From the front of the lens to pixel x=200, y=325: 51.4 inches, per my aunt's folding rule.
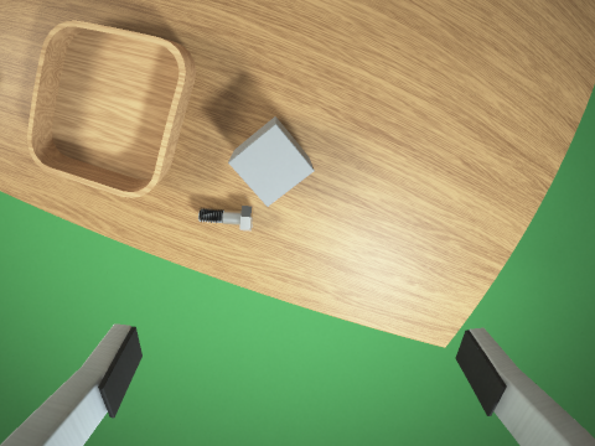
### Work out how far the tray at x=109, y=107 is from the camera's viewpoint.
13.5 inches

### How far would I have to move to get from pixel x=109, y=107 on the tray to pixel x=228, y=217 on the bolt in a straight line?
7.2 inches

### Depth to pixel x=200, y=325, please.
51.4 inches

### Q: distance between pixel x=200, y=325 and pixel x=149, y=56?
45.3 inches

